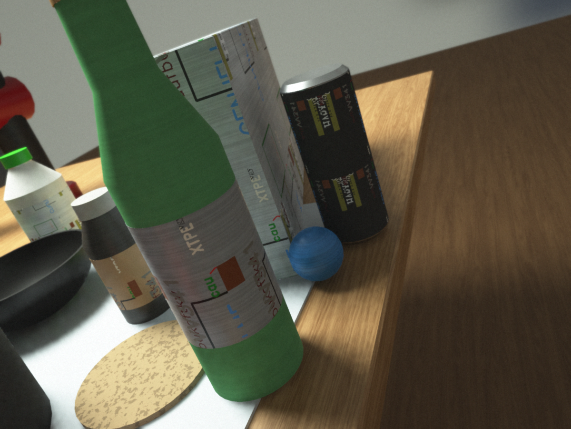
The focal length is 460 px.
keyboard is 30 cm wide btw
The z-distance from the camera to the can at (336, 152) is 33 cm.
